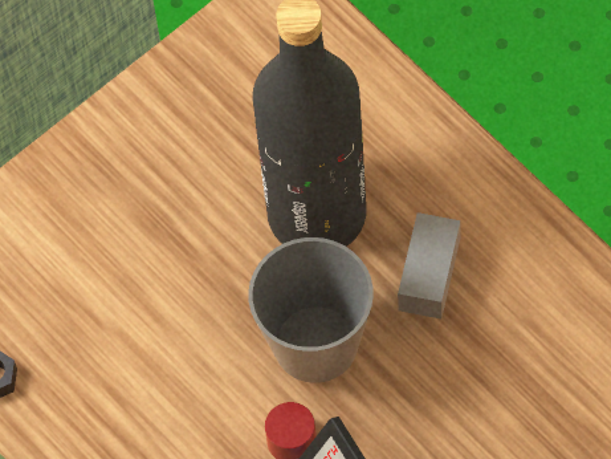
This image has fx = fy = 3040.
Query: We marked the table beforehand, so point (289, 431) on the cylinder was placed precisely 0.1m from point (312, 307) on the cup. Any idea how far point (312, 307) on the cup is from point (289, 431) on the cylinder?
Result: 0.1m
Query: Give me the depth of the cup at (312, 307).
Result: 1.97m
